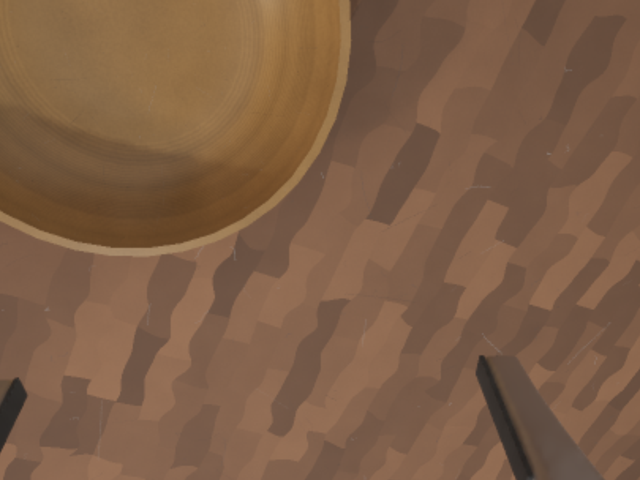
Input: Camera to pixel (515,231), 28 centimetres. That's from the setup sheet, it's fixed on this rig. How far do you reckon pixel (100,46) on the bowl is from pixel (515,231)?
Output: The distance from pixel (100,46) on the bowl to pixel (515,231) is 21 centimetres.
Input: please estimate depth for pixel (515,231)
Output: Measured from the camera, pixel (515,231) is 28 centimetres away.
